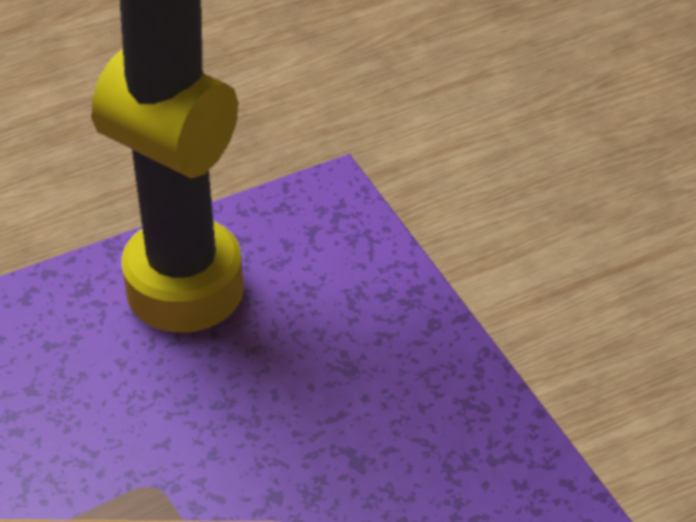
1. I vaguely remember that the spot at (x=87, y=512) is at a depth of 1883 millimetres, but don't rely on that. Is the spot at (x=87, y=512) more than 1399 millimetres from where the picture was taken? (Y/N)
N
